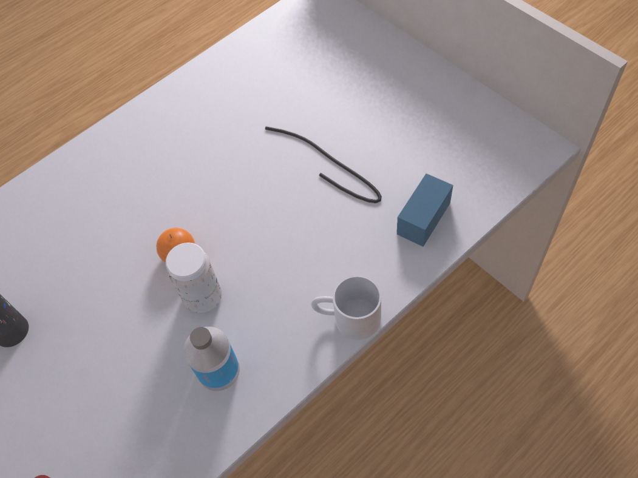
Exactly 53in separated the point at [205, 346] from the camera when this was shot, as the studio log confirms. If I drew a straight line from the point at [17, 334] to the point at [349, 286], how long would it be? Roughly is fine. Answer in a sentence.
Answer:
A straight line from the point at [17, 334] to the point at [349, 286] would be 30in long.
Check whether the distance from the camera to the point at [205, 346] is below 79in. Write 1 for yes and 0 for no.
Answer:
1
